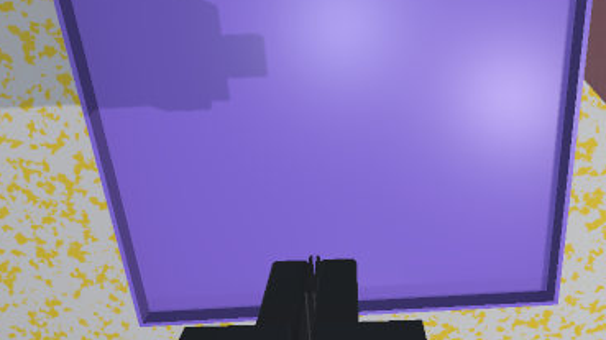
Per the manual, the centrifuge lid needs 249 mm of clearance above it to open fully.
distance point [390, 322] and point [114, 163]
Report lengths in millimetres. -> 193 mm
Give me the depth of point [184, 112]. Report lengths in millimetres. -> 224 mm
